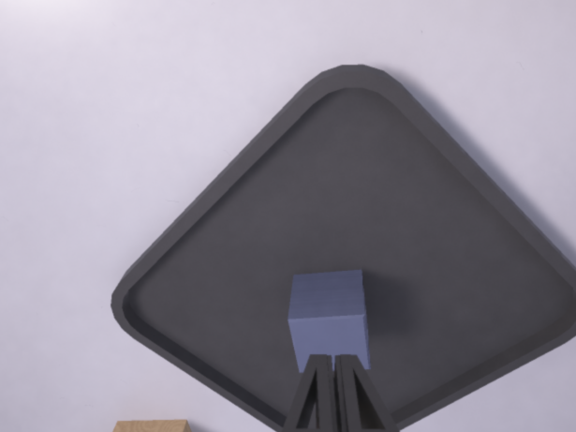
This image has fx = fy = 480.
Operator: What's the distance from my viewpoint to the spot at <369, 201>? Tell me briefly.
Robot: 28.1 centimetres.
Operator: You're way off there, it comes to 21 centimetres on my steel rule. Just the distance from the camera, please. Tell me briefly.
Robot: 21 centimetres from the camera.
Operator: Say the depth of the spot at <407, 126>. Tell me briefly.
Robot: The depth is 19.1 centimetres.
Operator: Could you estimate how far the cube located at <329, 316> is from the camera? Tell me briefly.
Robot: 20.4 centimetres.
